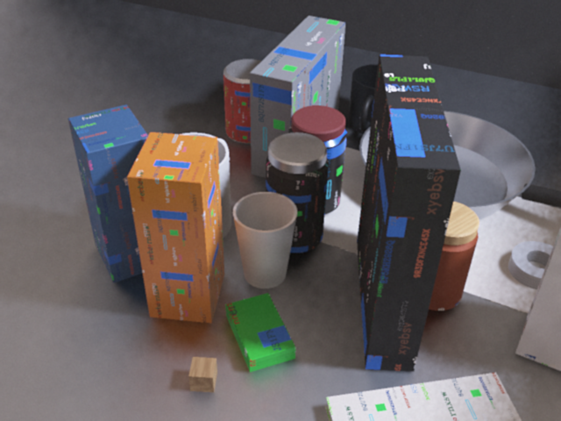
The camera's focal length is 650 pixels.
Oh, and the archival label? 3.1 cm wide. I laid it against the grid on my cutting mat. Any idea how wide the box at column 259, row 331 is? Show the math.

Depth: about 68.6 cm
Endpoints: (237, 341), (283, 321)
Apparent size = sqrt((283 - 237)^2 + (341 - 321)^2) = 50 px
Physical size = depth * apparent size / focal length = 68.6 * 50 / 650 = 5.3 cm
